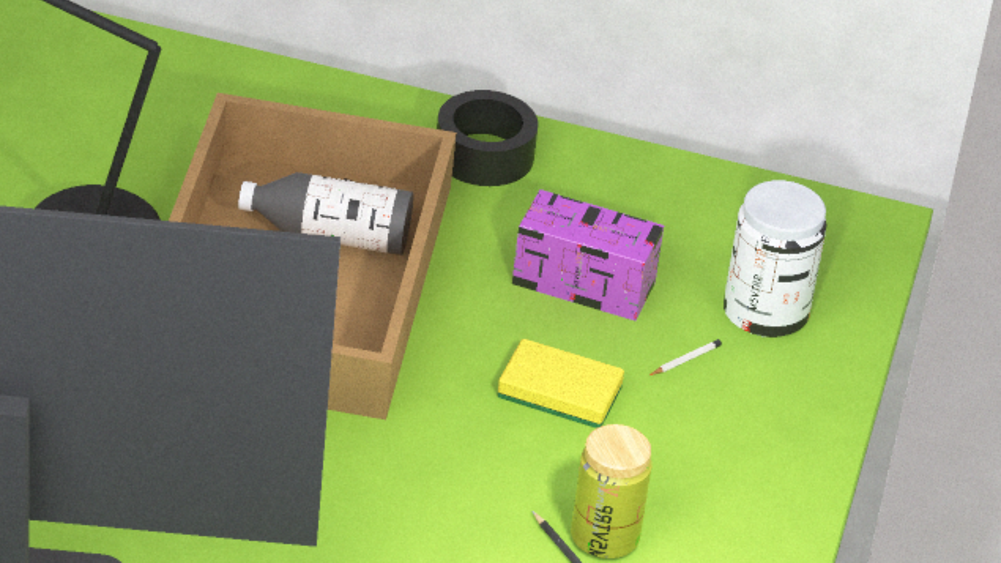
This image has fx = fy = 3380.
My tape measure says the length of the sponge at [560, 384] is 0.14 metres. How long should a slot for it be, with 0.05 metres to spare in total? 0.19 metres
